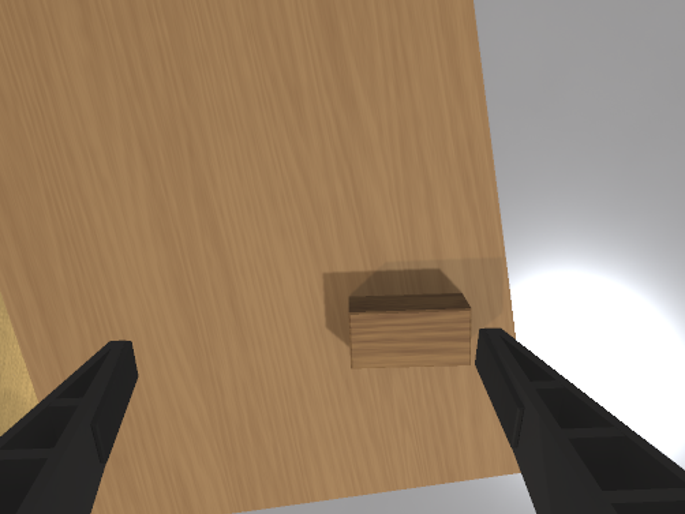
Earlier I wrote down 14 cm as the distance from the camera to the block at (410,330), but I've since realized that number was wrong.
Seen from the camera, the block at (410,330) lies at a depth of 35.3 cm.
